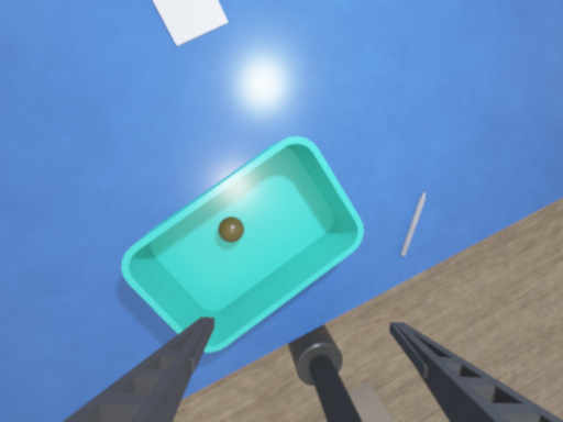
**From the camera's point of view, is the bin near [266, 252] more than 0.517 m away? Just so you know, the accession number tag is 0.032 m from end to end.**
no

